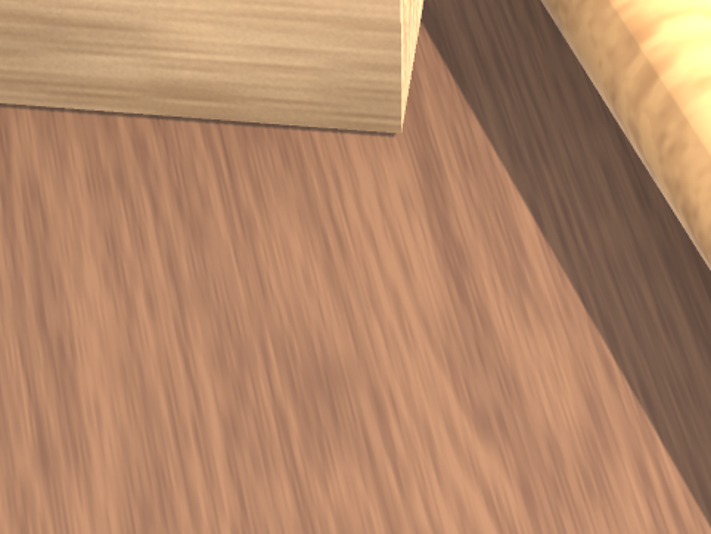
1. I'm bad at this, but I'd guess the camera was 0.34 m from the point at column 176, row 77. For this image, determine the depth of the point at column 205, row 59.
0.429 m
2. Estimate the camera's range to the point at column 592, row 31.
0.426 m
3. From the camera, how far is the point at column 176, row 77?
0.432 m
